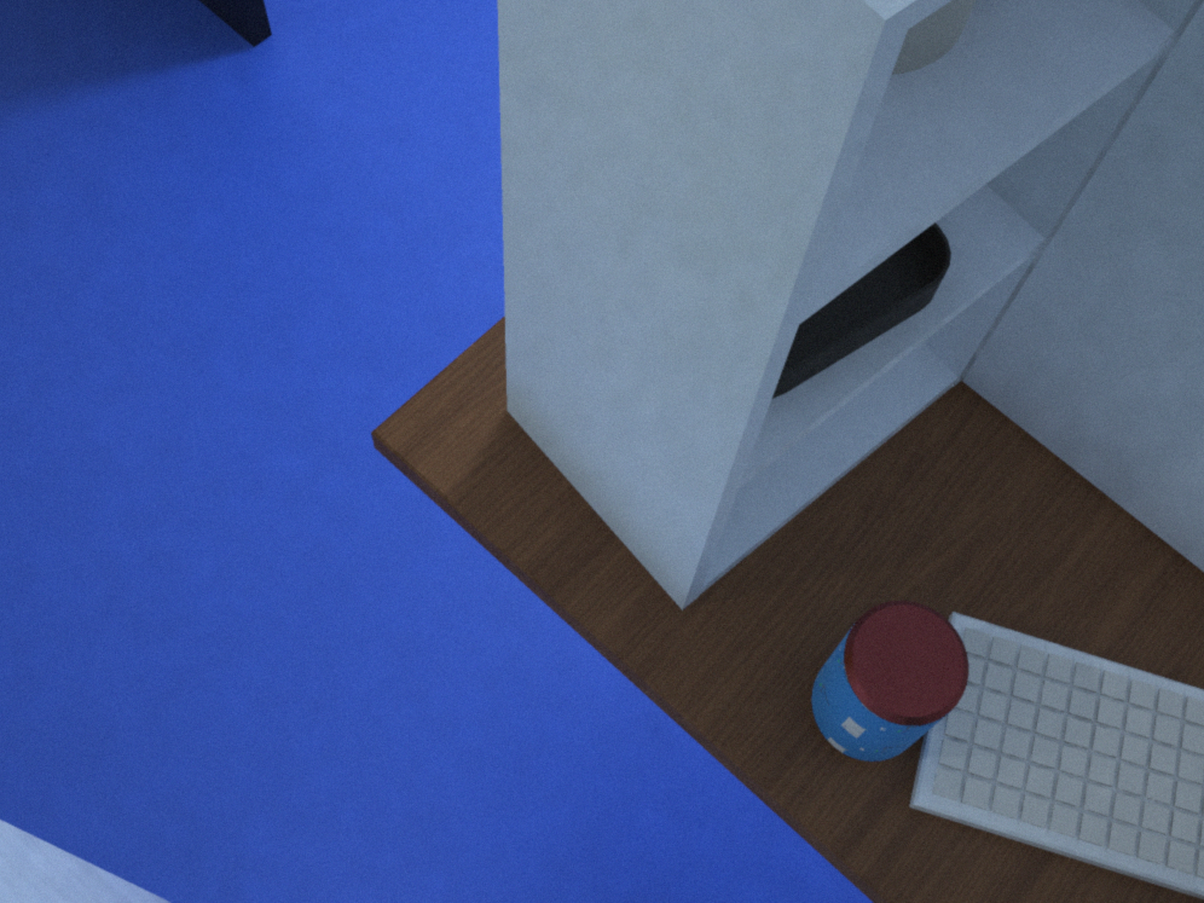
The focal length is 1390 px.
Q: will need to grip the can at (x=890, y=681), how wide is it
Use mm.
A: The physical width of the can at (x=890, y=681) comes out to 70mm.
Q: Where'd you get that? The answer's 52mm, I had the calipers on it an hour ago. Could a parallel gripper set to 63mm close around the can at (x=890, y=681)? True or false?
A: true
